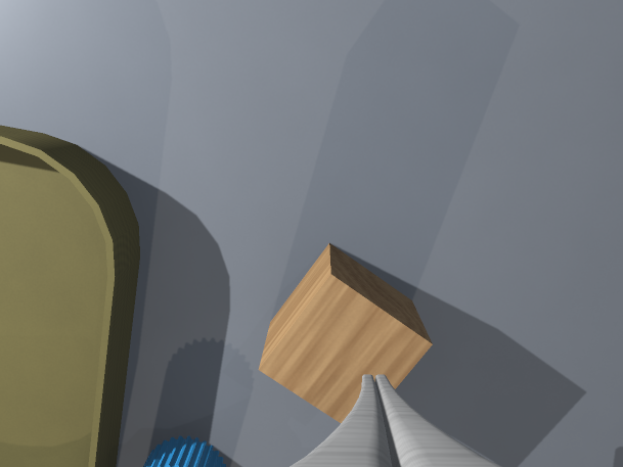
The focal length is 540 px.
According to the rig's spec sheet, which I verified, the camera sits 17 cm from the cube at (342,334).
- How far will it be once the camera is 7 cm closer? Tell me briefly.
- That would be 10 cm.
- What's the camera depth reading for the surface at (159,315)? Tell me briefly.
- Relative to the camera, the surface at (159,315) sits at a depth of 21.3 cm.
